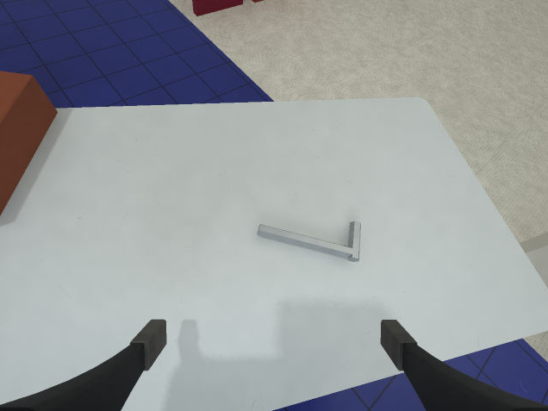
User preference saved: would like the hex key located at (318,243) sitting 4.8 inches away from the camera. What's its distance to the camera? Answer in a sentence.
The scene depth at the hex key located at (318,243) is 7.8 inches.
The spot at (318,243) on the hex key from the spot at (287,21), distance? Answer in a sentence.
In the real scene, the spot at (318,243) on the hex key and the spot at (287,21) are separated by 80.9 inches, point to point.
